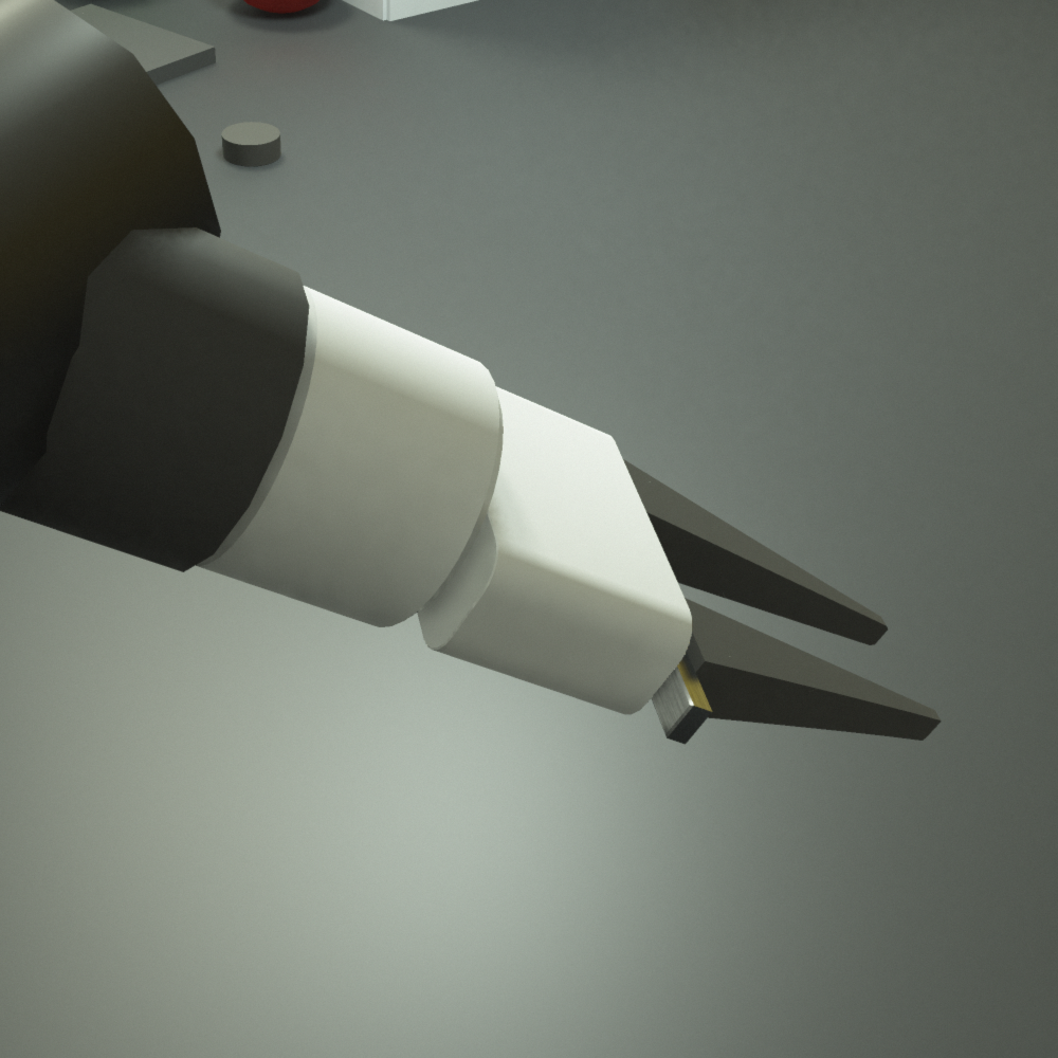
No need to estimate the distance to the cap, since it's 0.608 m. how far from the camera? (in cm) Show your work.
Depth ≈ 60.8 cm (given)
No estimate is needed, so the answer is 60.8 cm.
